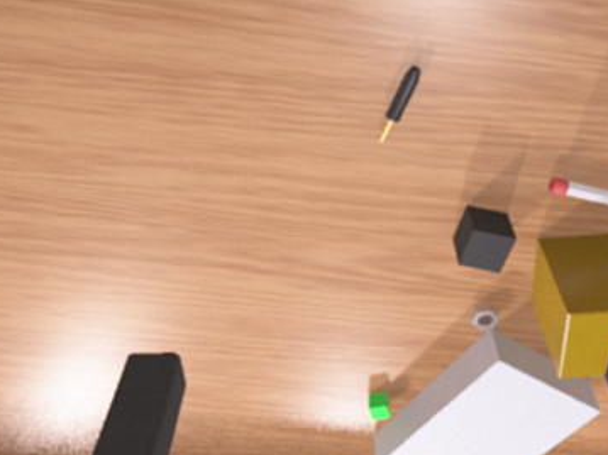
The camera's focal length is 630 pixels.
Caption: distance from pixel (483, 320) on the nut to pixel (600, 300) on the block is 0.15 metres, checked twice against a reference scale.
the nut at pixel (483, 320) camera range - 0.627 metres
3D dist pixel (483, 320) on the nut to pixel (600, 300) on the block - 0.15 metres
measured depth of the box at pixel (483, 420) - 0.656 metres
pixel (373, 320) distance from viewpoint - 0.643 metres
